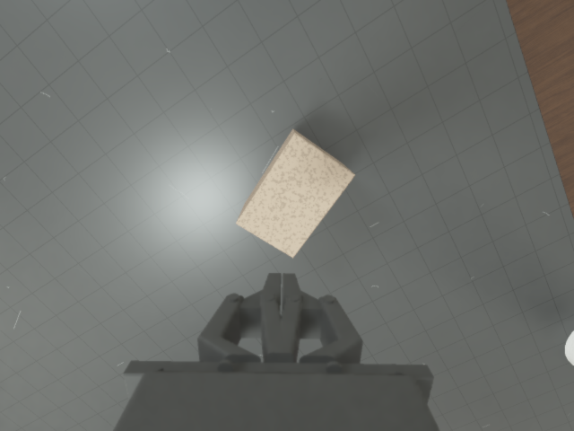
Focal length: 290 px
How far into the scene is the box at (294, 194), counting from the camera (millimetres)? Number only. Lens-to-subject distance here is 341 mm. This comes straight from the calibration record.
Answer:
341
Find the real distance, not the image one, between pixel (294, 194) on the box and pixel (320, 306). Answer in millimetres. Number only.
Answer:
186
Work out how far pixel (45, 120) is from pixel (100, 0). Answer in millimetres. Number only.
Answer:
170
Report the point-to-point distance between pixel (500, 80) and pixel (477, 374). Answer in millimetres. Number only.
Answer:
508
